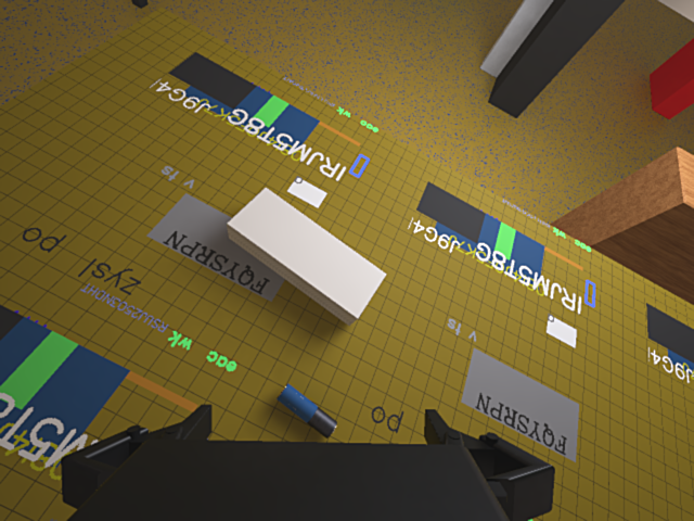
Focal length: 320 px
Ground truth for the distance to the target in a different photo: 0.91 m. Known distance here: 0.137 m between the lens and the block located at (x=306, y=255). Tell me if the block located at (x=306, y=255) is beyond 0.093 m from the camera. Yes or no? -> Yes.
